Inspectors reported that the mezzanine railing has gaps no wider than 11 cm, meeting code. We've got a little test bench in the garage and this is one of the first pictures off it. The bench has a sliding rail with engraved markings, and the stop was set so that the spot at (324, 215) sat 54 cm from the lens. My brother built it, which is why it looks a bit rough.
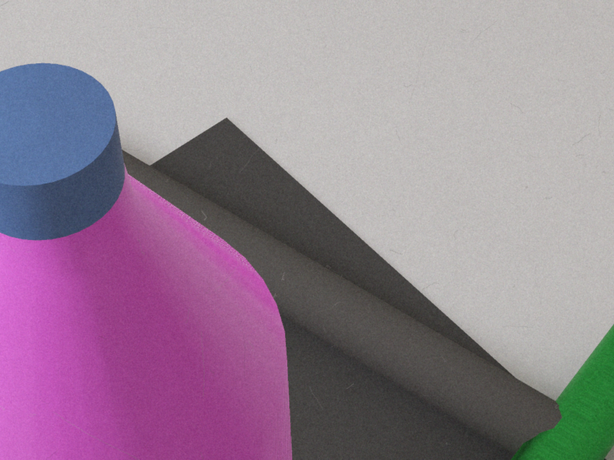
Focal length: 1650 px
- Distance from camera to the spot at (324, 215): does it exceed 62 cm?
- no
